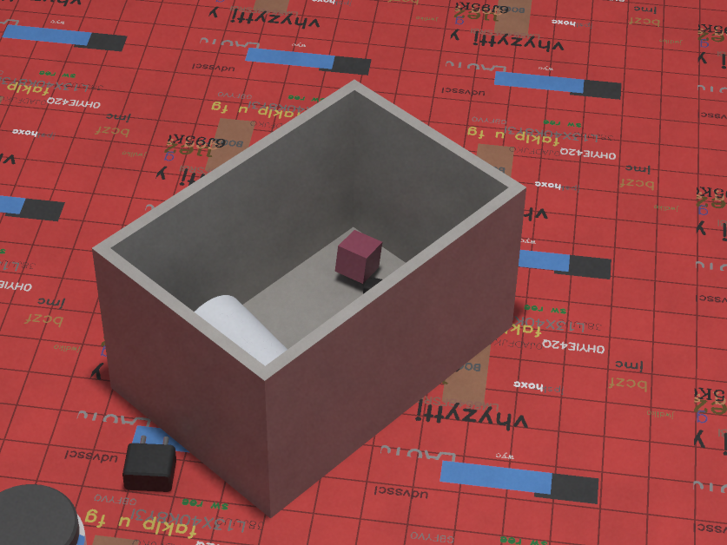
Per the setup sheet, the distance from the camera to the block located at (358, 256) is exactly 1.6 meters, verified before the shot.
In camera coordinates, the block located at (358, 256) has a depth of 1.6 meters.
